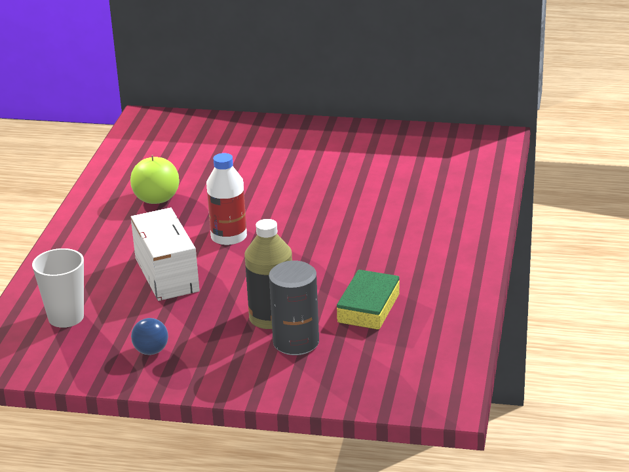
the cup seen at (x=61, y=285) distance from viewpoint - 2.15 metres
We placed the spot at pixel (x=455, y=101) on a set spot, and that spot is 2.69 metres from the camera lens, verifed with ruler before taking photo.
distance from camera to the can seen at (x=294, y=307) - 2.07 metres
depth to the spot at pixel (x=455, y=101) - 2.69 metres
